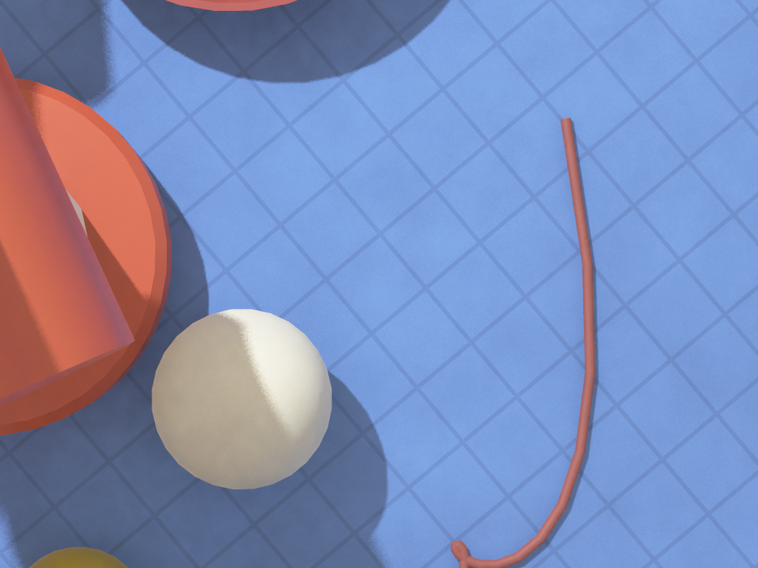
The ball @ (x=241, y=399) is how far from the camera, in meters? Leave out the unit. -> 0.649
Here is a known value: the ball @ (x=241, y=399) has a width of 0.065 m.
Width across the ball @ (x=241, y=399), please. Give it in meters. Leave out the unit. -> 0.065
